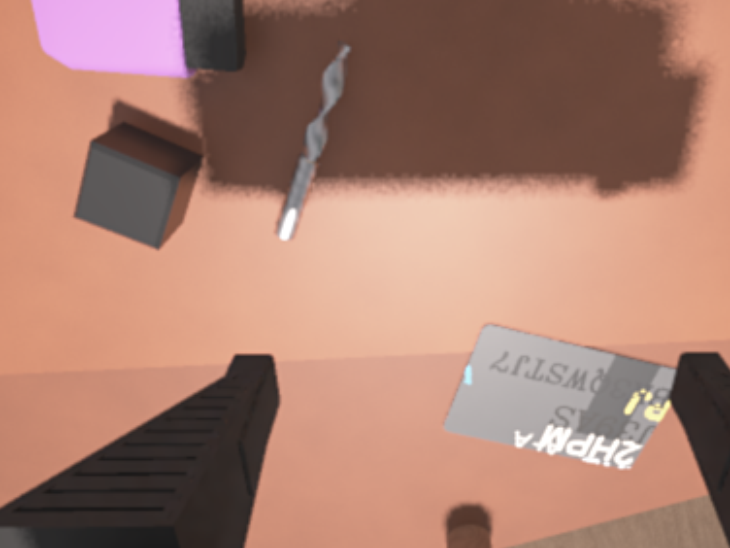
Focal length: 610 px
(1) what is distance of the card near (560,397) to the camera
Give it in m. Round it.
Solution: 0.23 meters
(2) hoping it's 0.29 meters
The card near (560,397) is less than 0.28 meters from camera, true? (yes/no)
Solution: yes
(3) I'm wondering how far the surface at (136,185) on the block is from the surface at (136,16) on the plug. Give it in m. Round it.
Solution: 0.04 meters
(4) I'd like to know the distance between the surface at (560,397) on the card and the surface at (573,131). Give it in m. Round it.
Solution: 0.11 meters
